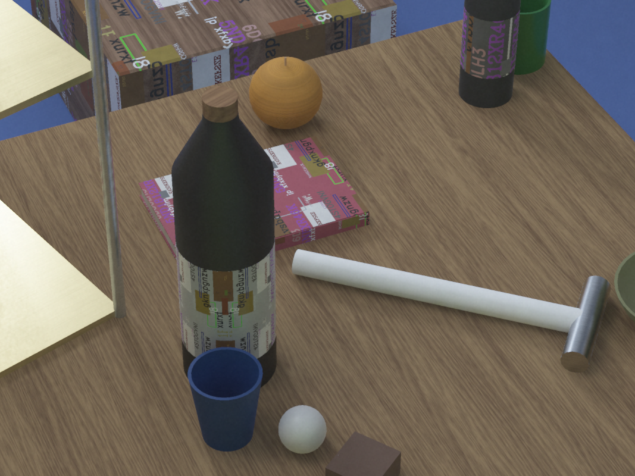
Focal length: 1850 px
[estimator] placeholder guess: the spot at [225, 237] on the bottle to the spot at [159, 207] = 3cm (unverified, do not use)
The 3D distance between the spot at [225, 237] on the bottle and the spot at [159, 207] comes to 32cm.
